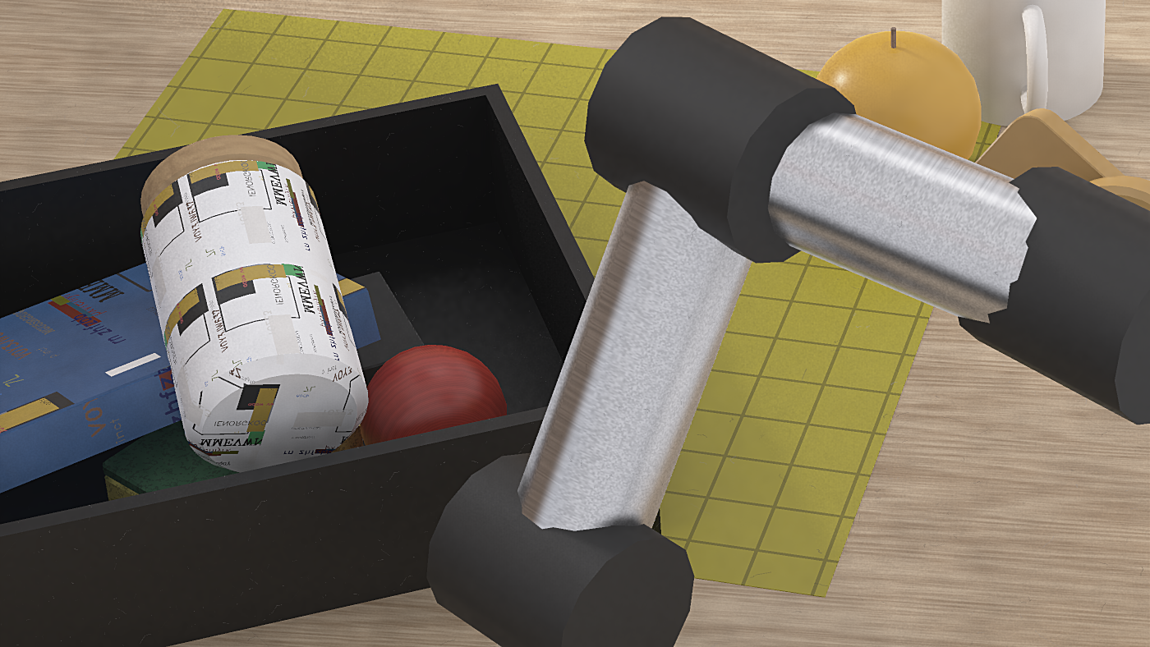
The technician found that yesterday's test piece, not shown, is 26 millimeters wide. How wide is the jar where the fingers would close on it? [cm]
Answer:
8
